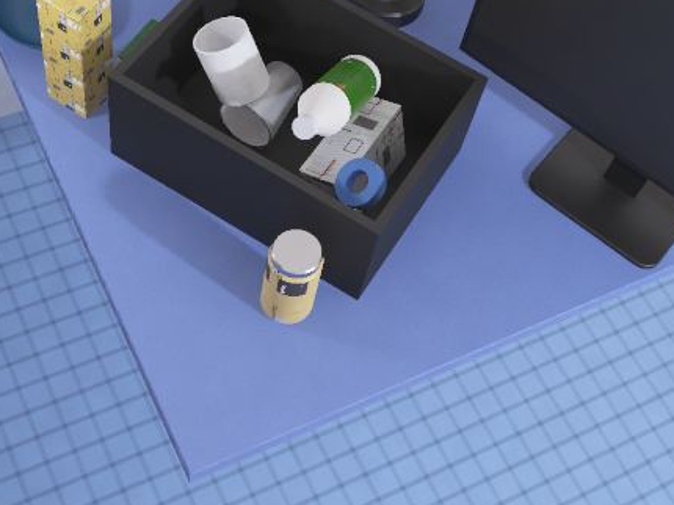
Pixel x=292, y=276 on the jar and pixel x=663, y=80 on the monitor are 54 centimetres apart.
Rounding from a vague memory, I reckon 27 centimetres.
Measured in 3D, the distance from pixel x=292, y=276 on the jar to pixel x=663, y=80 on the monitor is 54 centimetres.
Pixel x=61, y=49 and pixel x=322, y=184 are 39 centimetres apart.
